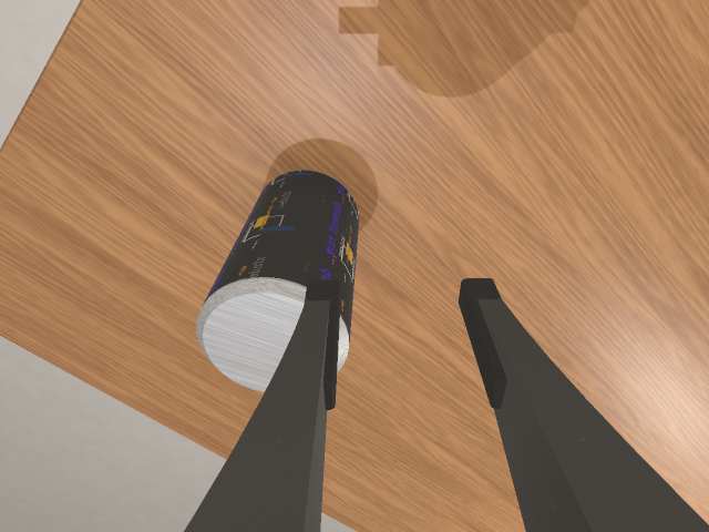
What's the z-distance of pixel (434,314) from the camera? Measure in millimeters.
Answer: 333 mm
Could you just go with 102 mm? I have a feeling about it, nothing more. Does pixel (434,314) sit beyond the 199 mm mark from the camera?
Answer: yes
